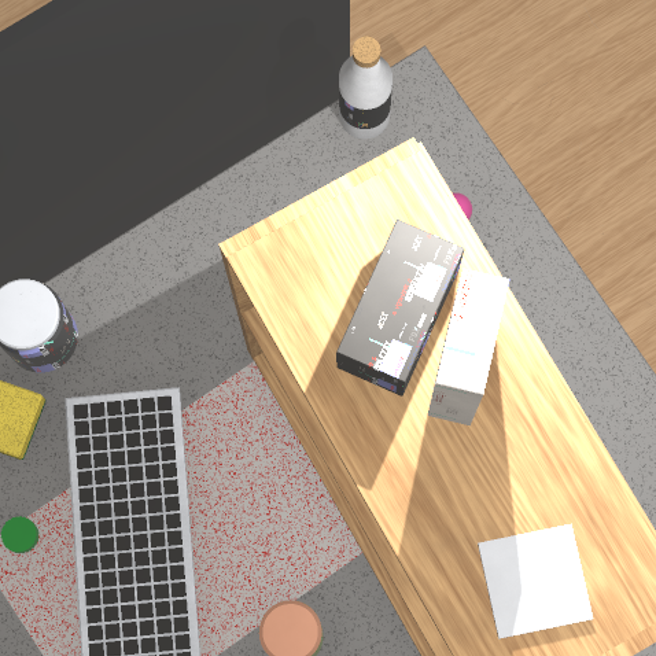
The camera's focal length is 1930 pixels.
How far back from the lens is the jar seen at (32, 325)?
2.09 metres
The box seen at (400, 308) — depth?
1.63 metres
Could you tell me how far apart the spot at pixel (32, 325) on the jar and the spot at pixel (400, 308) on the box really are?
0.6 metres
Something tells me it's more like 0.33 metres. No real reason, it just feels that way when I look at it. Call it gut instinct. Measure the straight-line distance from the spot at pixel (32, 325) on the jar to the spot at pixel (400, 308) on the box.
0.6 metres
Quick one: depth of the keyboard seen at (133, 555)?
2.17 metres
